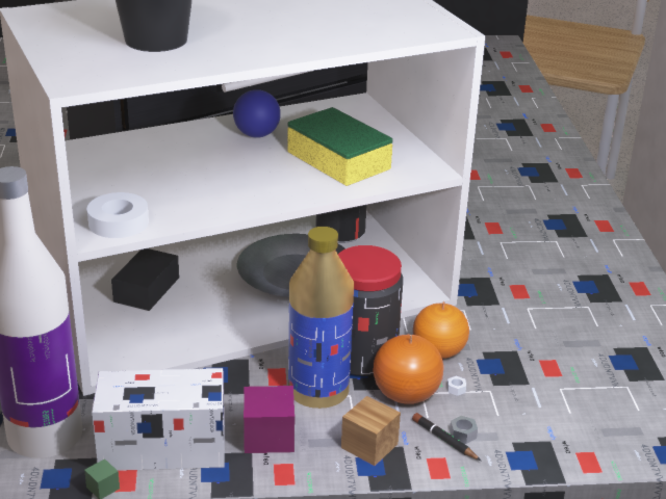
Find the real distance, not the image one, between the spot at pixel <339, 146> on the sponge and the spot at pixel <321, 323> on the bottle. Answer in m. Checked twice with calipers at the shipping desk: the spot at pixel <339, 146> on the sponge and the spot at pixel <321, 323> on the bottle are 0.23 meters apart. 0.23 meters
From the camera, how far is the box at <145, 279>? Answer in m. 1.388 meters
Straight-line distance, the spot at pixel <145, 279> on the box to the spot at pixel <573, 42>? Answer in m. 2.171 meters
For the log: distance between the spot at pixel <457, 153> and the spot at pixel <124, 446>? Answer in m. 0.519 meters
